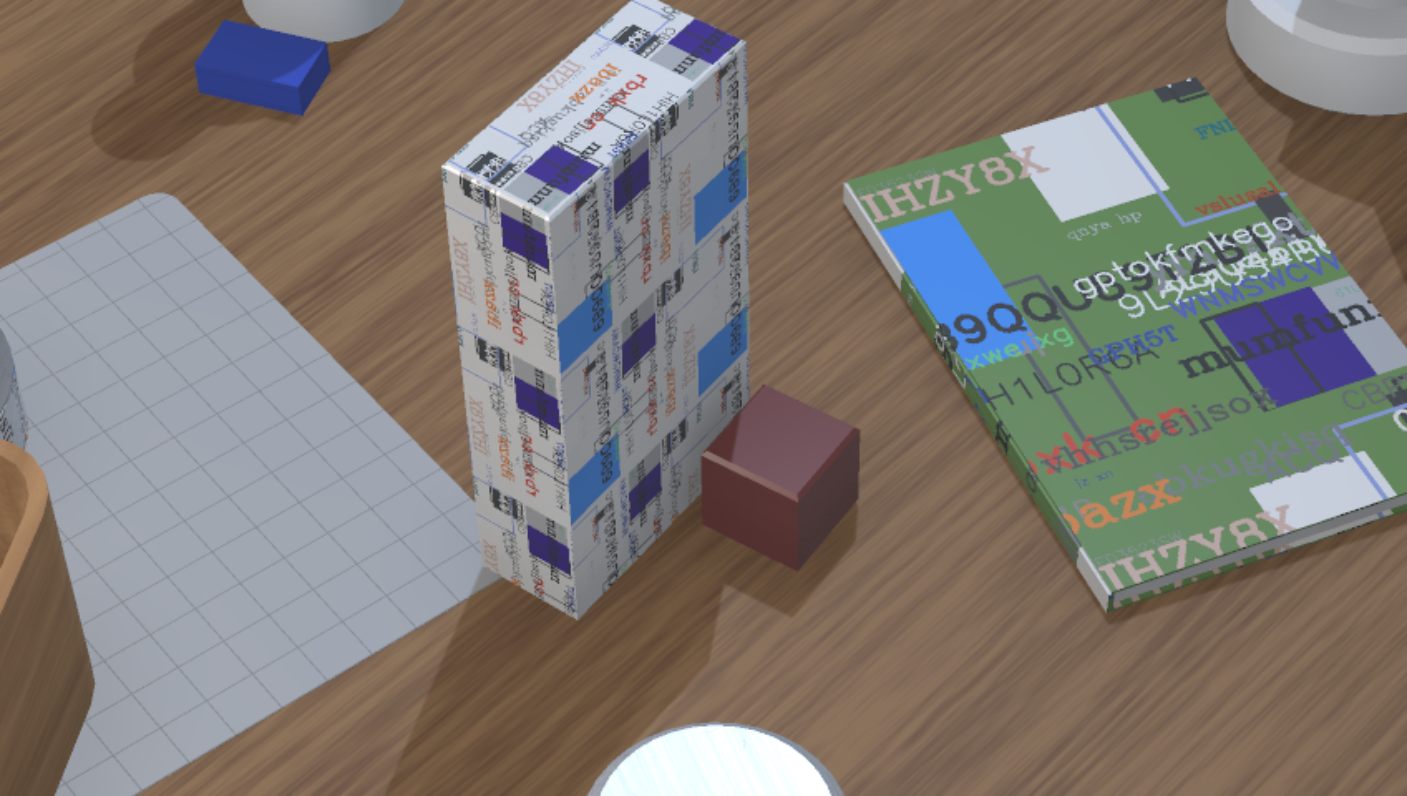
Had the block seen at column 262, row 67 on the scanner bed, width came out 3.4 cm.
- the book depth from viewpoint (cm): 127.2
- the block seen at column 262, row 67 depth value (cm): 138.1
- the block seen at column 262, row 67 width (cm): 3.4
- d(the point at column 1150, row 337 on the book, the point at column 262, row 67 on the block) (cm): 39.3
